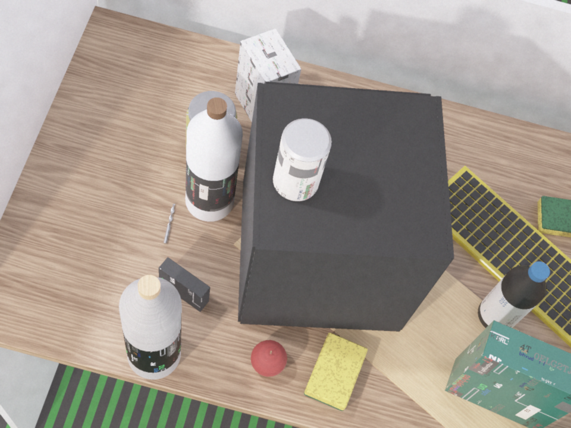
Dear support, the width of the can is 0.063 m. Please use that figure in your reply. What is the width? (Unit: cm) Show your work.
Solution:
Real size ≈ 6.3 cm (given)
So the width is 6.3 cm.
